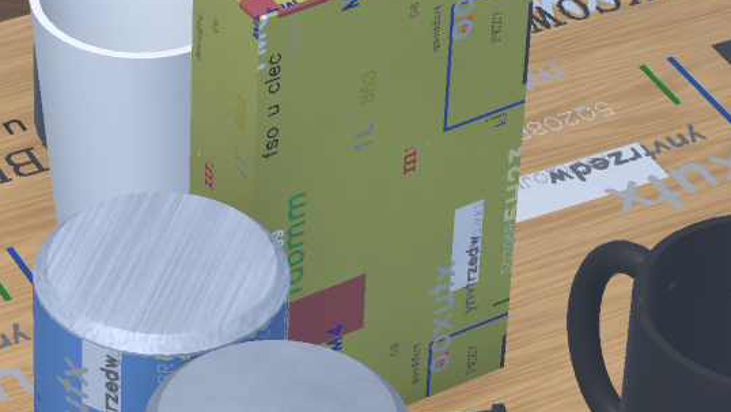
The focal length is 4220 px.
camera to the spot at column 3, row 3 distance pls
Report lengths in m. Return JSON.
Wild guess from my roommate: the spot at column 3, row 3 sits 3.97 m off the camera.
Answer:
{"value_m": 2.44}
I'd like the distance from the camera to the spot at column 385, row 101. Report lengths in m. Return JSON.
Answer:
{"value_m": 1.25}
